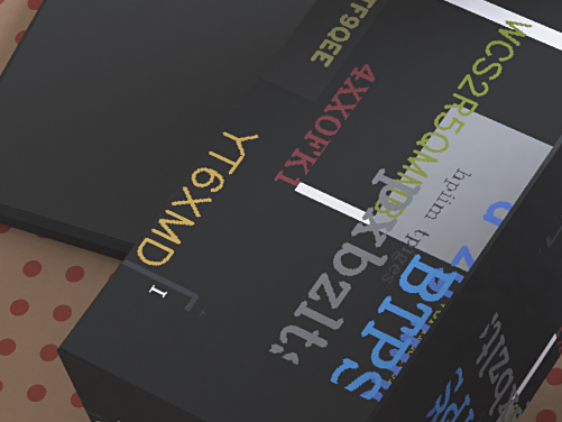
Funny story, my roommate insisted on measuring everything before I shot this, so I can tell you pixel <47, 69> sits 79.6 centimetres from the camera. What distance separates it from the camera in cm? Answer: Using the given value, 79.6 centimetres.
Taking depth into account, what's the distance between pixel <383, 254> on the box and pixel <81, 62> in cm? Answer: Straight line: 14.9 centimetres.
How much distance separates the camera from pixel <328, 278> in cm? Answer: 67.3 centimetres.
